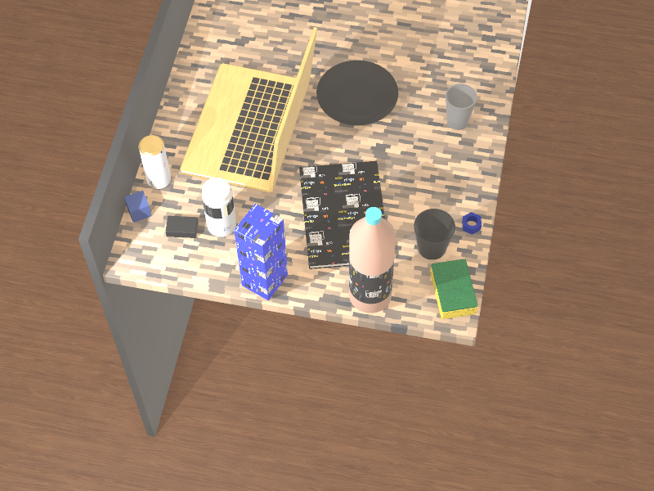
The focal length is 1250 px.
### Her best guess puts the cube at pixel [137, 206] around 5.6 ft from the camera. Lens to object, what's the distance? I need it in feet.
8.6

